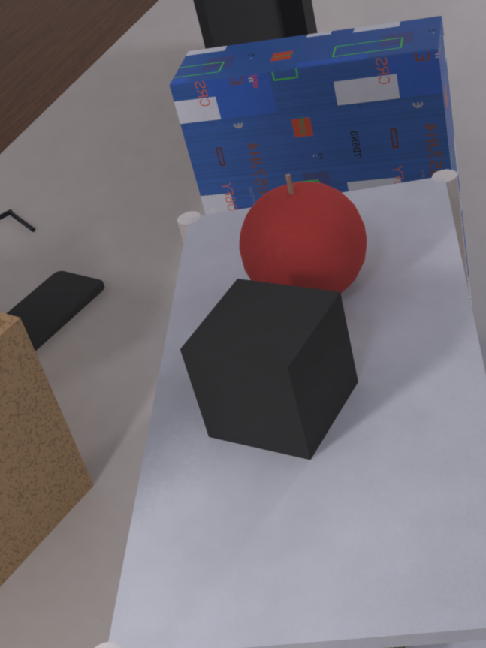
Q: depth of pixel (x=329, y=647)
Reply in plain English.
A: Pixel (x=329, y=647) sits 35.5 cm from the camera.
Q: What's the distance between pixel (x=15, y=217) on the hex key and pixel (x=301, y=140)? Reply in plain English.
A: Between pixel (x=15, y=217) on the hex key and pixel (x=301, y=140), the distance is 58.1 cm.
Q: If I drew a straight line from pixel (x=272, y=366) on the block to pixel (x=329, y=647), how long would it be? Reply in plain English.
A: A string stretched from pixel (x=272, y=366) on the block to pixel (x=329, y=647) would measure 10.9 cm.
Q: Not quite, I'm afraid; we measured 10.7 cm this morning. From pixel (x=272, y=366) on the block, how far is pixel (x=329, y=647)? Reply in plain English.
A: Measured point to point, pixel (x=272, y=366) on the block and pixel (x=329, y=647) are 10.7 cm apart.
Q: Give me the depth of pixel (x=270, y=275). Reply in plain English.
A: Along the camera's viewing axis, pixel (x=270, y=275) is 47.7 cm out.
